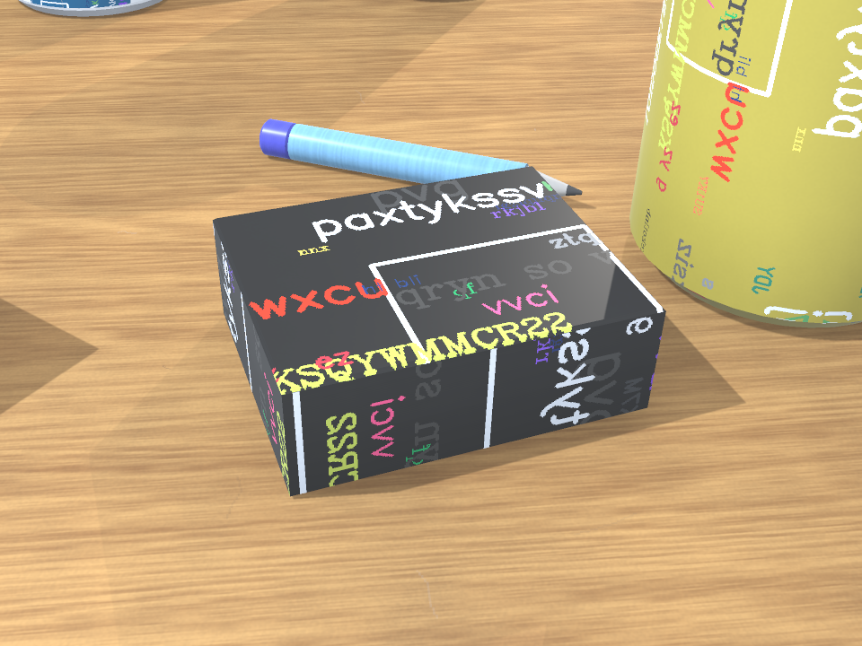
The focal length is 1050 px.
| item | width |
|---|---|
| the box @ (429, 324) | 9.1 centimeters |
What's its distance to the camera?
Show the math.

Physical size ≈ 9.1 cm, as given
Endpoints: (241, 360), (623, 265)
Size in pixels = √((623 − 241)² + (360 − 265)²) = 394 px
Depth = focal length × physical size / size in pixels = 1050 × 9.1 / 394 = 24.3 cm
